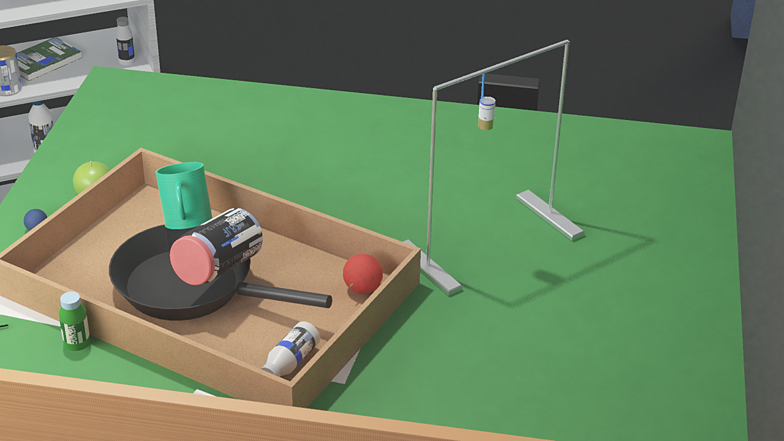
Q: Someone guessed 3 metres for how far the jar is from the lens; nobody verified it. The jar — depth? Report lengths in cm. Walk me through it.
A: Real span ≈ 16.4 cm
Edge pixels: (174, 269), (258, 224)
Apparent span = √((258 − 174)² + (269 − 224)²) = 95 px
Focal length ≈ 1400 px
Depth = focal length × real span / apparent span = 1400 × 16.4 / 95 = 241.7 cm
